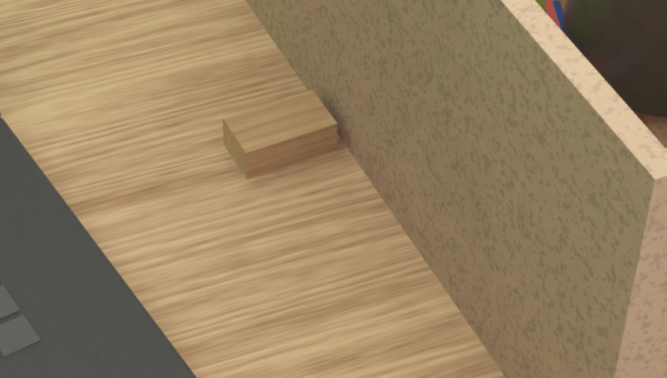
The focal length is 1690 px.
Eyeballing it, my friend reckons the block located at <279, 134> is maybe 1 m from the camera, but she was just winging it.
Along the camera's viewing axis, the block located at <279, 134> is 0.76 m out.
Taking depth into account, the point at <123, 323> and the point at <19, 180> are 0.1 m apart.
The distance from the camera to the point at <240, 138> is 0.76 m.
